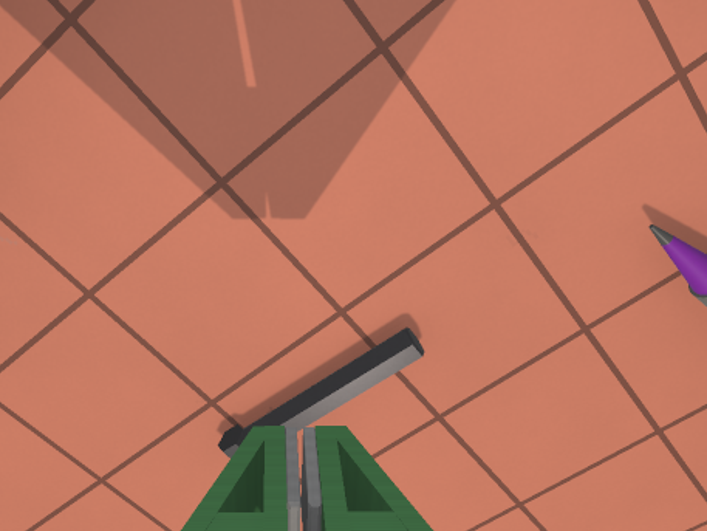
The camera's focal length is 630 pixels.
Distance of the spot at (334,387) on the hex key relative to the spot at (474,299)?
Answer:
Approximately 3.5 cm.
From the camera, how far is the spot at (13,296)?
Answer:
About 12.4 cm from the camera.
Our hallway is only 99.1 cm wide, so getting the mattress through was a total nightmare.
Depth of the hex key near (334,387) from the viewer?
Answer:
13.6 cm or so.
